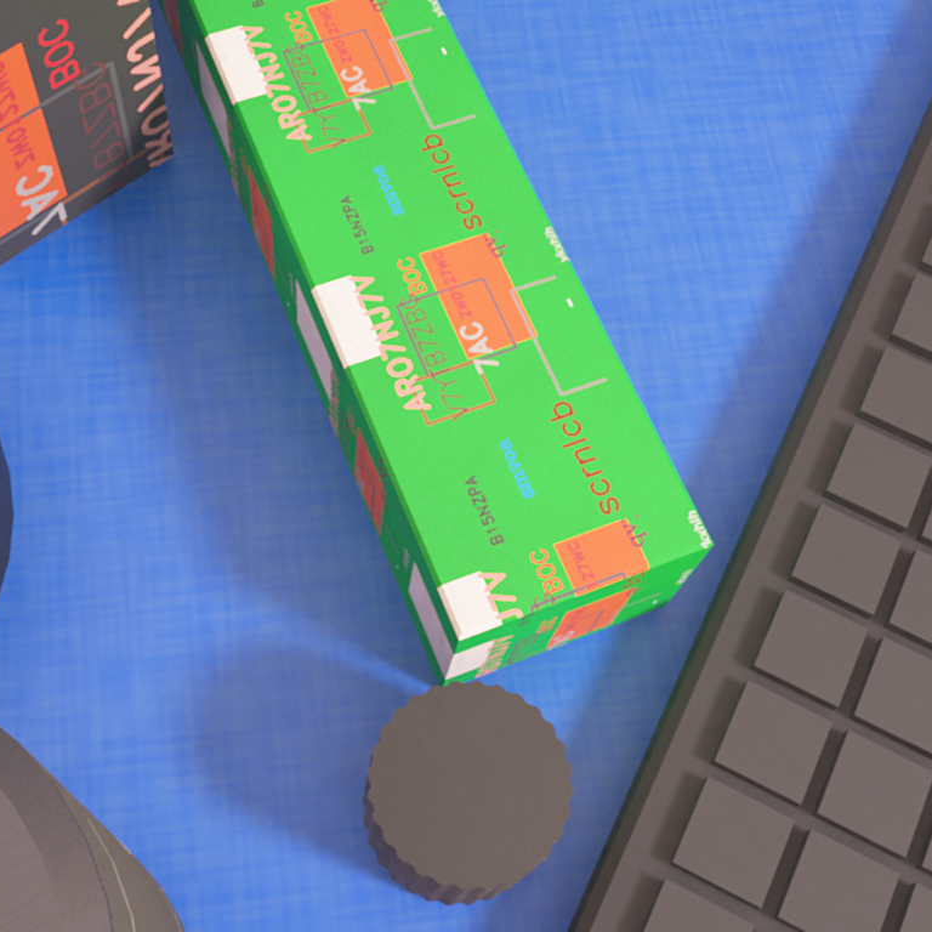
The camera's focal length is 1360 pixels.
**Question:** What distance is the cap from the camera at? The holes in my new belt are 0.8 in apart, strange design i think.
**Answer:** 8.6 in

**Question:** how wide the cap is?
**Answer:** 1.3 in

